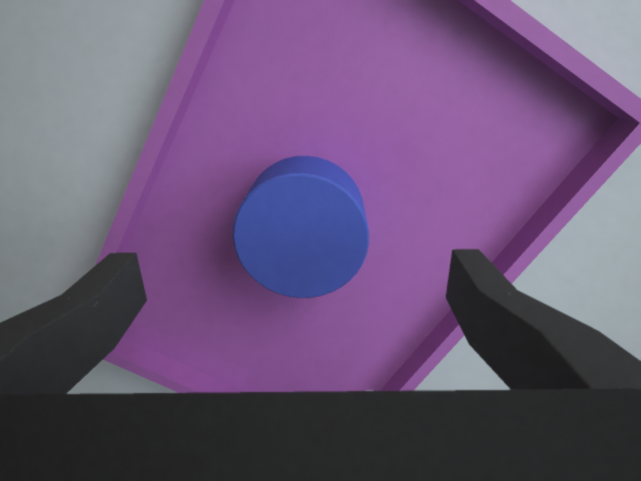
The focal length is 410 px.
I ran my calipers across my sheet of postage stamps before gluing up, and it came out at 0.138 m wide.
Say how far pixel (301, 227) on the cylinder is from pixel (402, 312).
Approx. 0.087 m
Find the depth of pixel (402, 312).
Approx. 0.226 m
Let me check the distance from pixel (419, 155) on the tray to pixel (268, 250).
Approx. 0.081 m
